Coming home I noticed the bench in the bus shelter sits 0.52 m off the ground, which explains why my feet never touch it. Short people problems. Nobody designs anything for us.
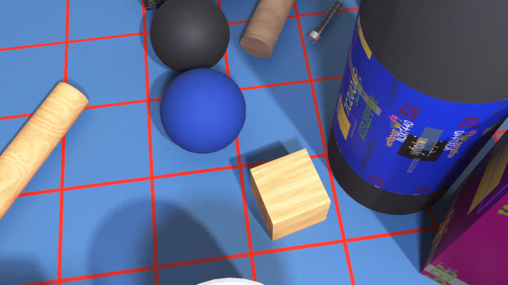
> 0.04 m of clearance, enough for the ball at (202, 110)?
nope
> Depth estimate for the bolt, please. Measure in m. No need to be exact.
around 0.45 m
